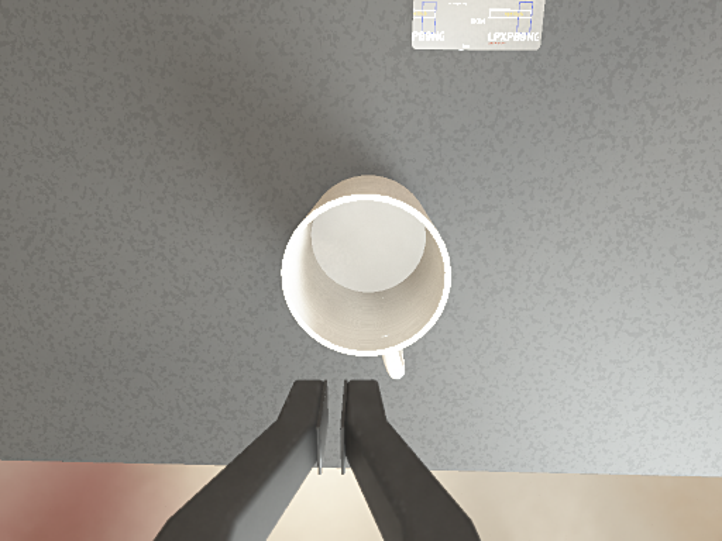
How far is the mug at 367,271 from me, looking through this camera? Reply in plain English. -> Approximately 14.7 in.
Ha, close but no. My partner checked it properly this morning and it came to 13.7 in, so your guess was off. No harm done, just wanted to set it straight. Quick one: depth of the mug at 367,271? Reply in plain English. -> It's 13.7 in away.
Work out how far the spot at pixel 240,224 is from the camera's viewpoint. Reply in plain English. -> The camera is 13.6 in from the spot at pixel 240,224.
